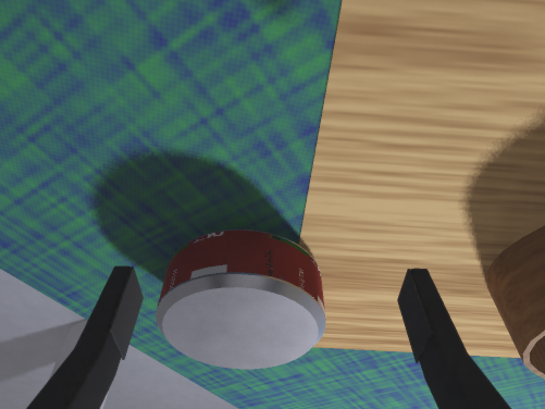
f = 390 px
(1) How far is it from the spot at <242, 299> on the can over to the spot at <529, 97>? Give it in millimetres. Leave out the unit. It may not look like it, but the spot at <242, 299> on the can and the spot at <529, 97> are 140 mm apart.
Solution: 140
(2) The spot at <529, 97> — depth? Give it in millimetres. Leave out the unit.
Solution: 148
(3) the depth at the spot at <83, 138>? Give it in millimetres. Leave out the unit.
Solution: 162
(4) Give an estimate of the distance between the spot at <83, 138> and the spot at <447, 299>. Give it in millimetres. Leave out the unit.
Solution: 214
